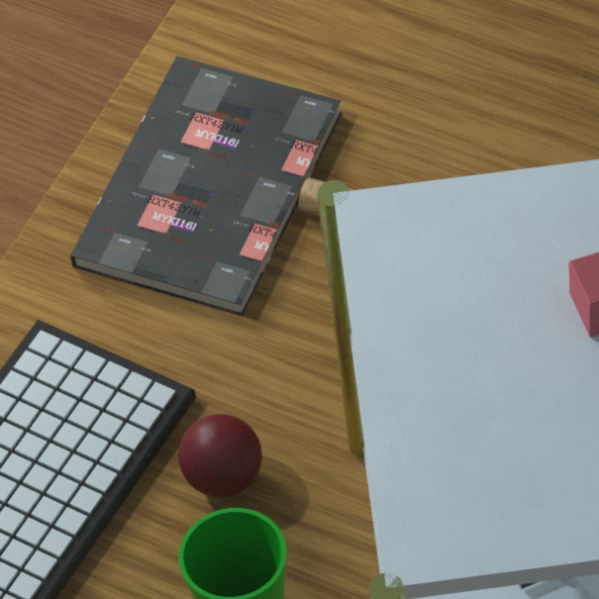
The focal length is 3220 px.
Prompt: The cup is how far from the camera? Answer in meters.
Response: 2.13 m or so.

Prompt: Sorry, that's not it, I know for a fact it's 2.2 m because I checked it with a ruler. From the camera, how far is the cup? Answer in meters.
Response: It's 2.2 m.

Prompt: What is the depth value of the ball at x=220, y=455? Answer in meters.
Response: 2.23 m from the camera.

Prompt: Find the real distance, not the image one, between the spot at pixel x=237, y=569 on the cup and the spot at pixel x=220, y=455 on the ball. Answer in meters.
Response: 0.08 m

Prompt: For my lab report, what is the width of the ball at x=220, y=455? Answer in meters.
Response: 0.06 m

